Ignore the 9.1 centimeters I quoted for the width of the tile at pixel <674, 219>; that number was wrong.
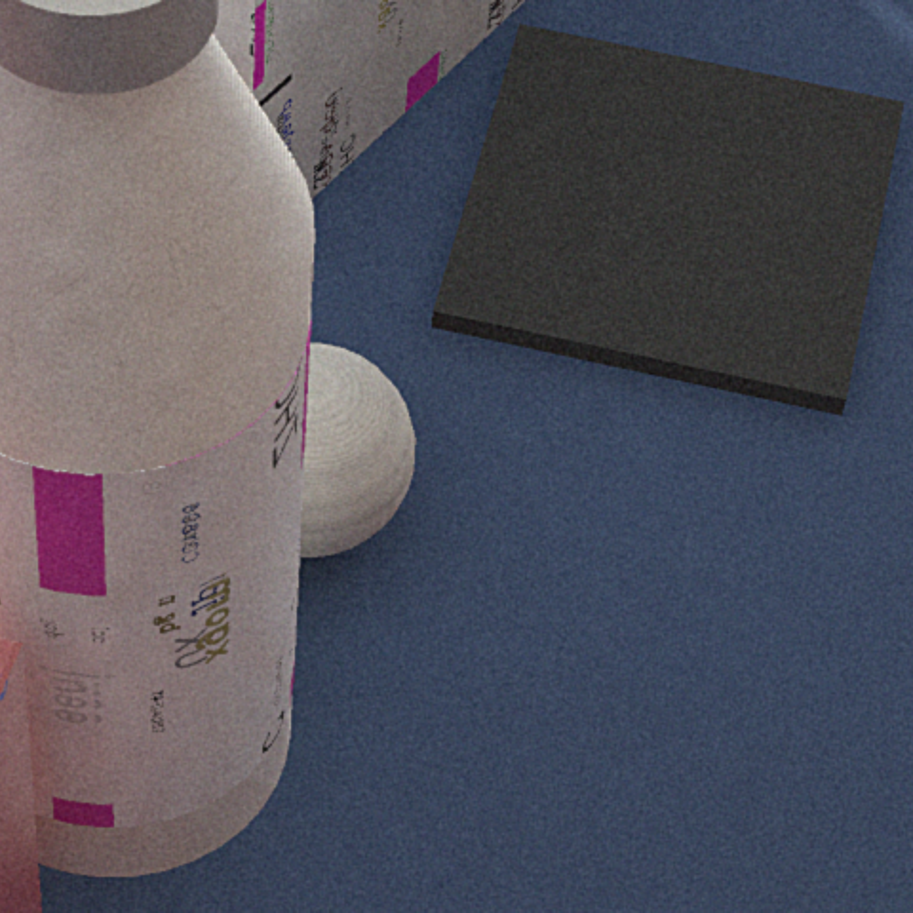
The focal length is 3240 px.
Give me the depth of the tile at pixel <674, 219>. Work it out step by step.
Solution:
Physical span ≈ 7.3 cm
Opposite edges: (474, 173), (872, 258)
Span in pixels = √((872 − 474)² + (258 − 173)²) = 407 px
Depth = focal length × physical span / span in pixels = 3240 × 7.3 / 407 = 58.1 cm
